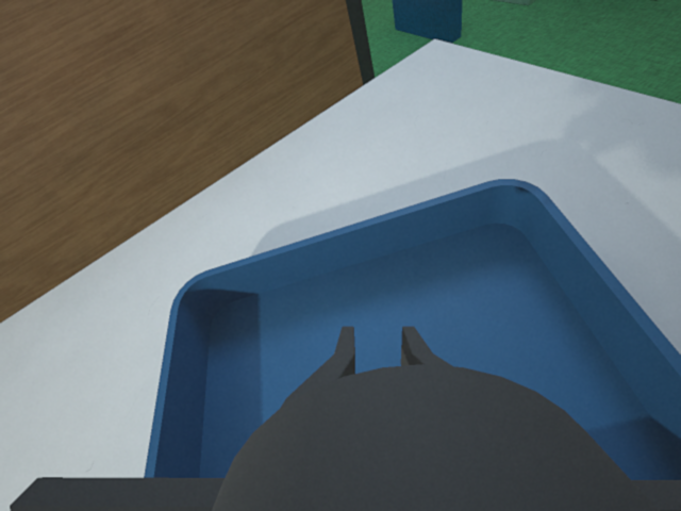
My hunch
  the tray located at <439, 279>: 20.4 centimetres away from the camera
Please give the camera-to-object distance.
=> 23.4 centimetres
